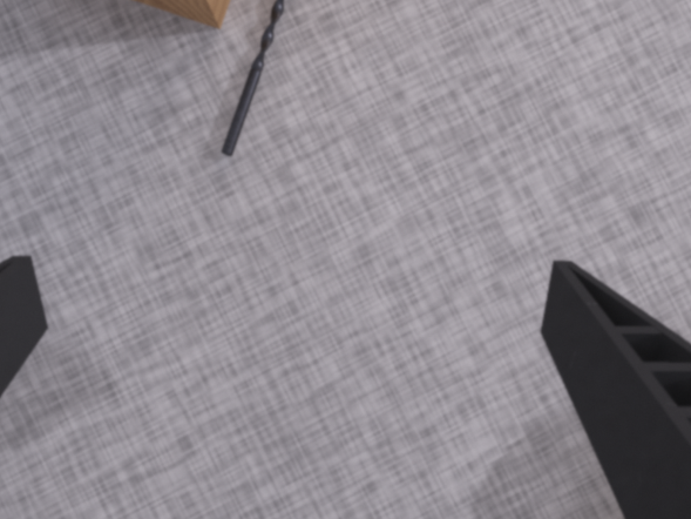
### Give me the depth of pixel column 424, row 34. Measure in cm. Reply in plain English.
I'd estimate 19.6 cm.

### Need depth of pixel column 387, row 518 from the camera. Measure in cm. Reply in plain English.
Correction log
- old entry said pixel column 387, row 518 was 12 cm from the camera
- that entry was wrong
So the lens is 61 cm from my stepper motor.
It's roughly 19.1 cm from the lens.

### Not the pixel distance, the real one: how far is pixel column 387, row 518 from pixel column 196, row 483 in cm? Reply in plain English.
5.9 cm

